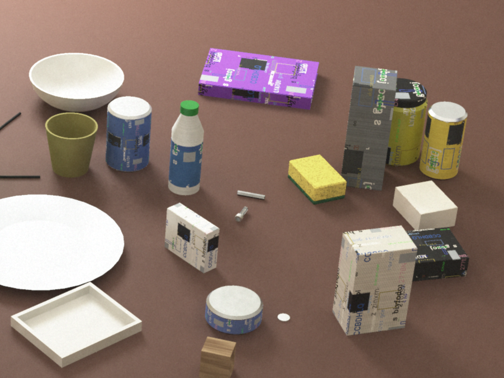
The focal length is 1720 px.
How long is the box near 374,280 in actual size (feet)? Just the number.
0.5
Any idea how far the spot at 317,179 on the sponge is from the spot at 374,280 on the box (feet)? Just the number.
1.3
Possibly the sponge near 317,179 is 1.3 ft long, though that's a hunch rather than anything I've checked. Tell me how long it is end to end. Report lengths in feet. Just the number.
0.3
